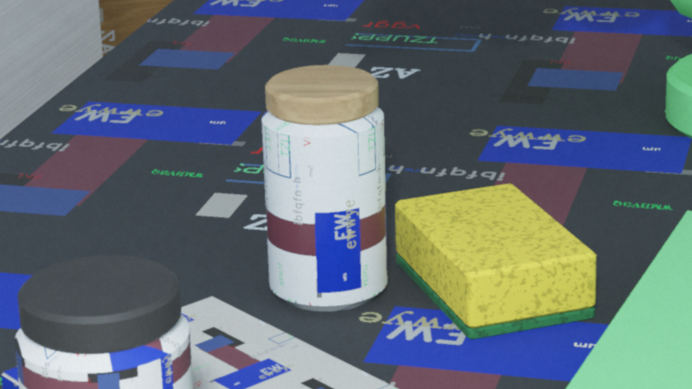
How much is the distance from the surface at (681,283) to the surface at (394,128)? 36.8 centimeters
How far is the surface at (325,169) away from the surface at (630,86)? 43.7 centimeters
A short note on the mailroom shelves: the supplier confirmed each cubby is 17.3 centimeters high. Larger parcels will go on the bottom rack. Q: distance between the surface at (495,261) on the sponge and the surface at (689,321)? 11.2 centimeters
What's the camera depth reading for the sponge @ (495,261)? 100.1 centimeters
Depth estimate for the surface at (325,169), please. 100.2 centimeters
